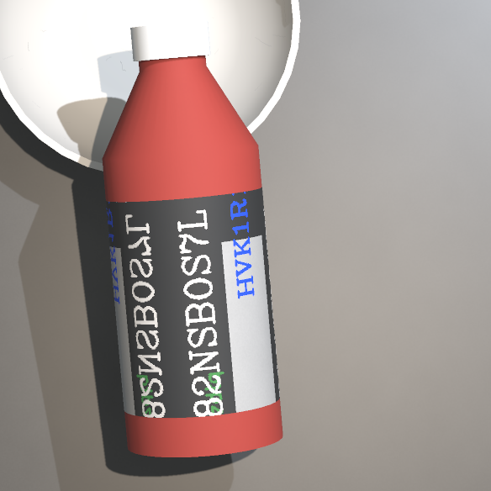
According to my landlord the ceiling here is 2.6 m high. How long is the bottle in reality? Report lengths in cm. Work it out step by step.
Distance from the camera: about 76.3 cm
Edge pixels: (168, 23), (207, 455)
Apparent size = sqrt((207 - 168)^2 + (455 - 23)^2) = 434 px
Focal length: about 2030 px
True size = distance from the camera * apparent size / focal length = 76.3 * 434 / 2030 = 16.3 cm
